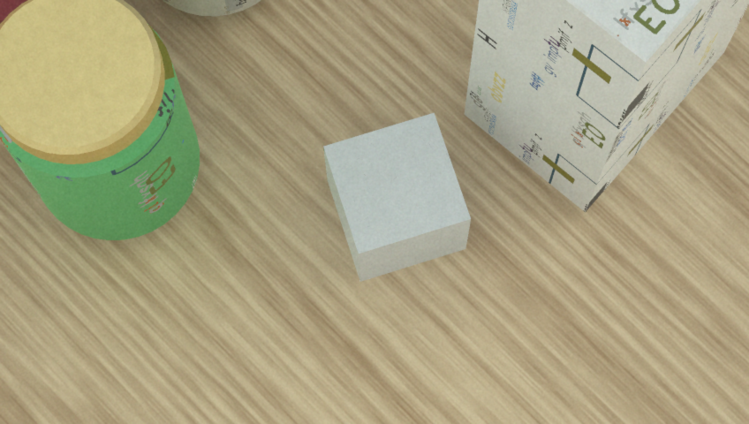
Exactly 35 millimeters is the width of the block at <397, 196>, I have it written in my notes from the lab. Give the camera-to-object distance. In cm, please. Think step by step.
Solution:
Actual span = 3.5 cm (from the question)
Edge pixels: (338, 215), (456, 178)
Apparent span = √((456 - 338)² + (215 - 178)²) = 124 px
Focal length ≈ 1710 px
Distance from the camera = focal length · actual span / apparent span = 1710 · 3.5 / 124 = 48.3 cm
